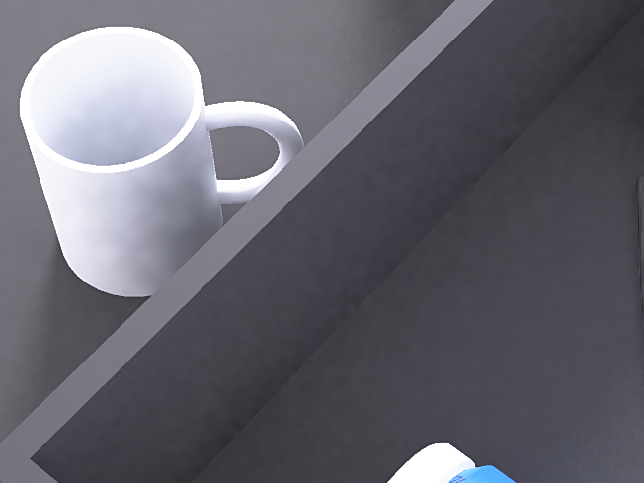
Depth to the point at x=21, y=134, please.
75.2 centimetres
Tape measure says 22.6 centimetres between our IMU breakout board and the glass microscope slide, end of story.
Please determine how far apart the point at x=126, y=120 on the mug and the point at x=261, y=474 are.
16.2 centimetres
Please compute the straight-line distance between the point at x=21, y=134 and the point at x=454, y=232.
19.7 centimetres
